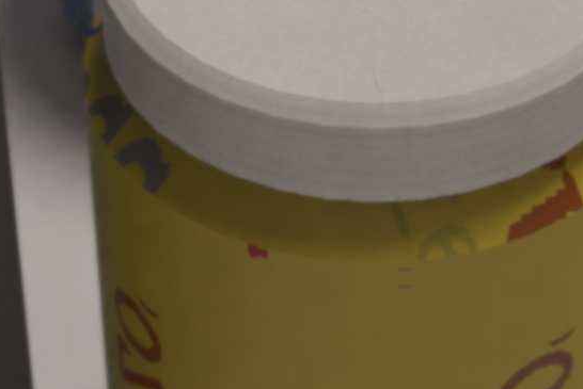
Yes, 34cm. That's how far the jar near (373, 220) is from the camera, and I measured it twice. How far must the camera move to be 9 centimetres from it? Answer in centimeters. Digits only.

25

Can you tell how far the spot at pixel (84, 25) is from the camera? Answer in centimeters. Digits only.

48.5

